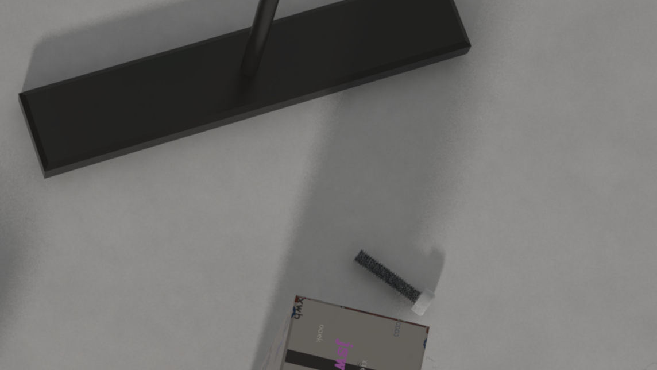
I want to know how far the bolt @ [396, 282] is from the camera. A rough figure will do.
Roughly 79 centimeters

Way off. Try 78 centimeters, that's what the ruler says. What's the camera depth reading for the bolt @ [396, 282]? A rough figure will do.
78 centimeters

